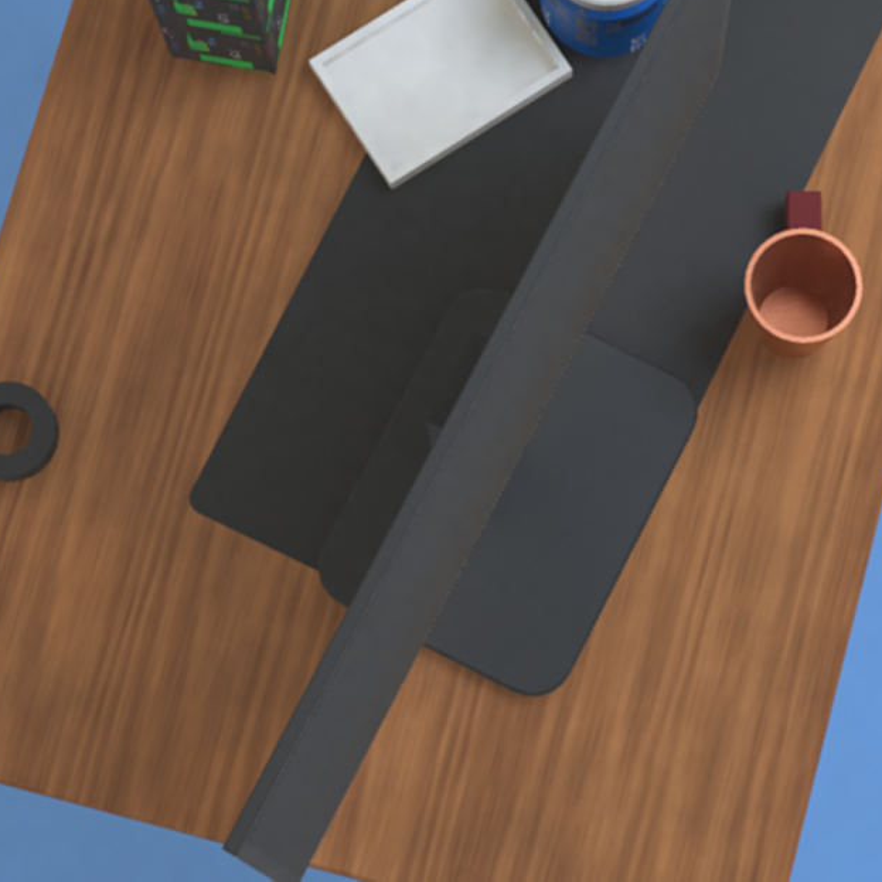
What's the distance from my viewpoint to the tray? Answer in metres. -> 2.08 metres.
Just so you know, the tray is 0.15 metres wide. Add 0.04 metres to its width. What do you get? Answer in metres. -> 0.19 metres.
